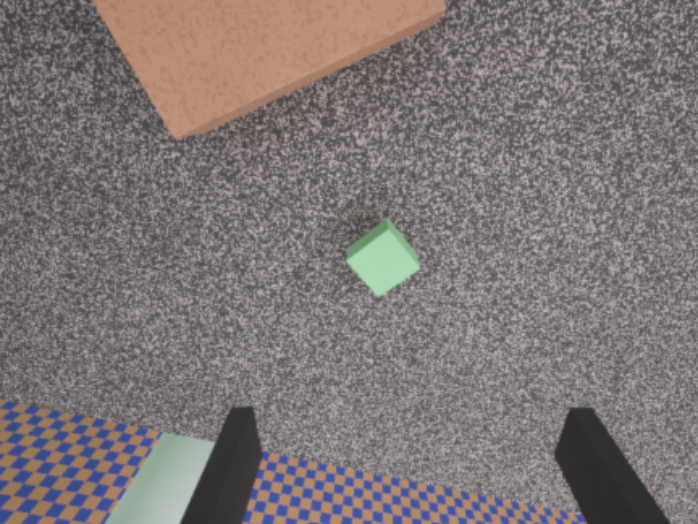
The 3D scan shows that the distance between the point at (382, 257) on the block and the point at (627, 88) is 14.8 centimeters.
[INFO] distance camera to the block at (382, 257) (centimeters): 19.7
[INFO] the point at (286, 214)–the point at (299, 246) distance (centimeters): 2.1
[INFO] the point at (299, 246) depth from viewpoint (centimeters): 22.1
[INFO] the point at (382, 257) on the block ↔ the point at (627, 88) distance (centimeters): 14.8
